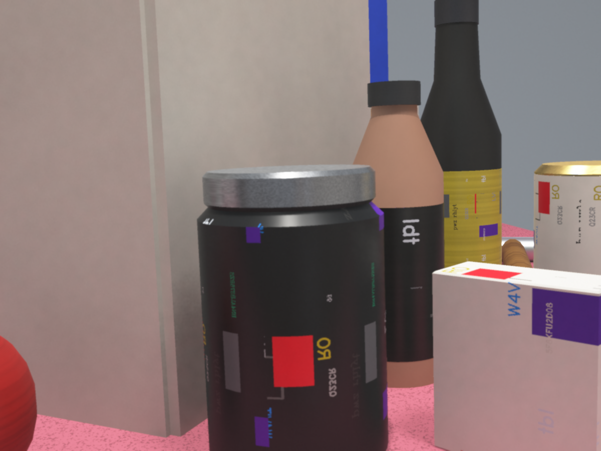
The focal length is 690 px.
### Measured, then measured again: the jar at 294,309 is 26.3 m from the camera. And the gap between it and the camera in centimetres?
It looks closer to 26.3 centimetres, so I'd double-check that 26.3 m.

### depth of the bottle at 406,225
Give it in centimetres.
37.6 centimetres

